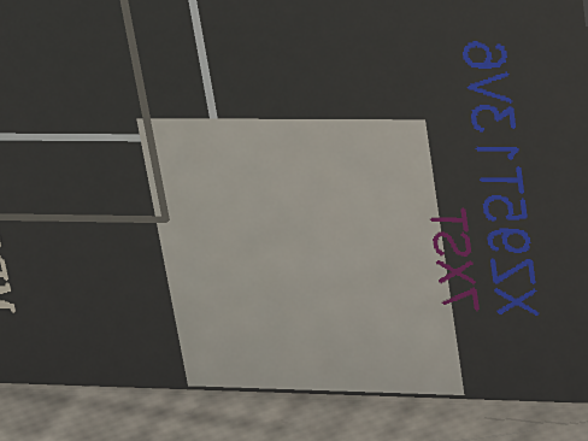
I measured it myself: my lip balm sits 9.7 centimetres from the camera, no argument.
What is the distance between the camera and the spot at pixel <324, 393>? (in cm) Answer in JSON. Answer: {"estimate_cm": 45.3}
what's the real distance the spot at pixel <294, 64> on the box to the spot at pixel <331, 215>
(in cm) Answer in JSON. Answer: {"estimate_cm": 2.4}
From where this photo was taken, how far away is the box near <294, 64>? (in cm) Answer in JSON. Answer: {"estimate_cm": 42.4}
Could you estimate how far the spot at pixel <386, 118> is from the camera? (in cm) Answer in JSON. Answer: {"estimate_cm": 42.5}
